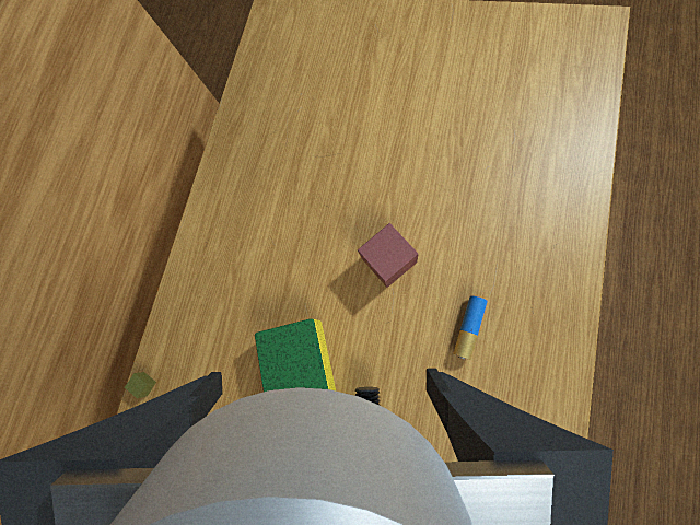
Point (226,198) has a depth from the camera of 454mm.
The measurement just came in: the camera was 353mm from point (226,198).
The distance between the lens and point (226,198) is 353mm.
